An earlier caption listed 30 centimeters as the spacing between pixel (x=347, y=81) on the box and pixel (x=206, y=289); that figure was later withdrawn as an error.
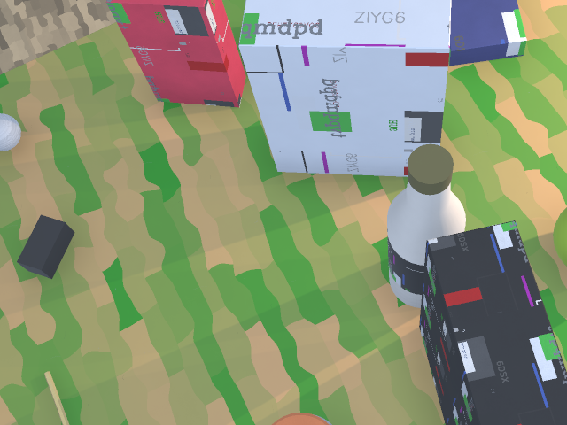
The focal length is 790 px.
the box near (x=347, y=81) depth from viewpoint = 63.1 centimeters.
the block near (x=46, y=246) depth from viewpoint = 77 centimeters.
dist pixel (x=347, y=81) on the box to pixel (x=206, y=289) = 25.3 centimeters.
